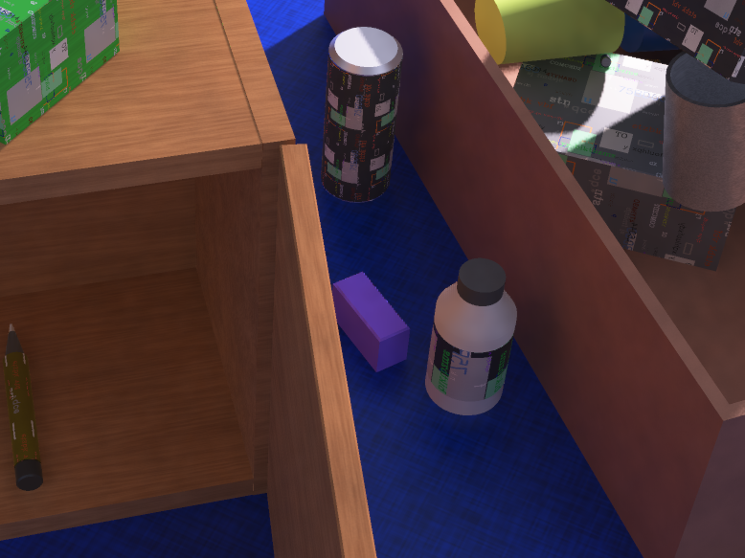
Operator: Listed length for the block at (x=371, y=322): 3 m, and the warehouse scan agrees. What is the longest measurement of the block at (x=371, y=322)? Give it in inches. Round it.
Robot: It looks closer to 3 inches, so I'd double-check that 3 m.
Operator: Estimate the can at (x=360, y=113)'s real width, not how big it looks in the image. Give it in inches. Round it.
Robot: 2 inches wide.
